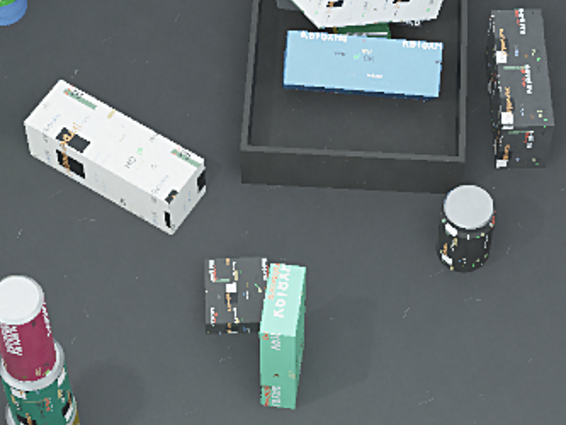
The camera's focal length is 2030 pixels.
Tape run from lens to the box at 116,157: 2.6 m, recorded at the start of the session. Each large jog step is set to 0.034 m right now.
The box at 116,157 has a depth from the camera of 2.6 m.
